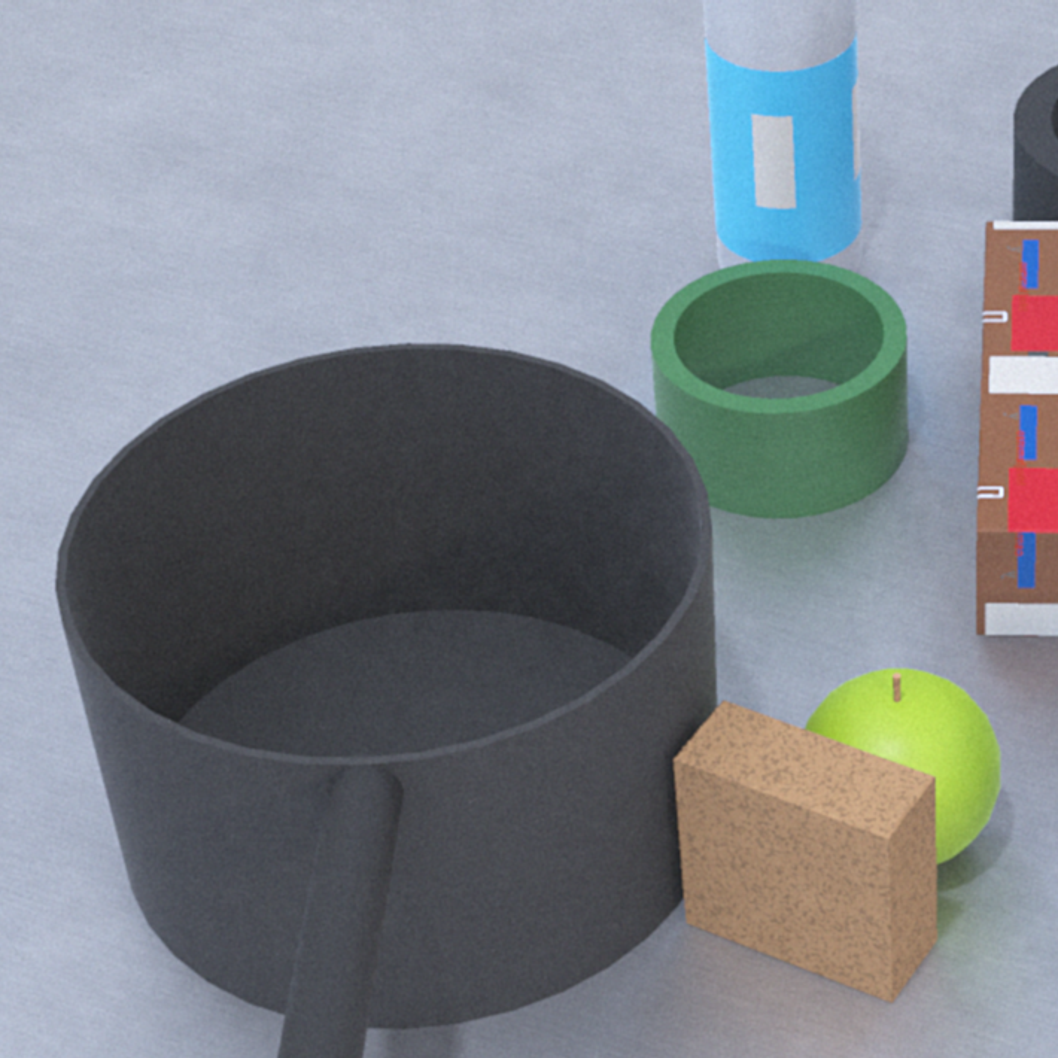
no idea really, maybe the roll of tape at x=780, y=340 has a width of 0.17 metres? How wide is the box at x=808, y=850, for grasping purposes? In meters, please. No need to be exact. It measures about 0.08 metres.
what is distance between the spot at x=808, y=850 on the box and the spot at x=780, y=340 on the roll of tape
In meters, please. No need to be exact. Looks like 0.31 metres.
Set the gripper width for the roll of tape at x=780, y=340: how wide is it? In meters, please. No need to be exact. 0.09 metres, roughly.
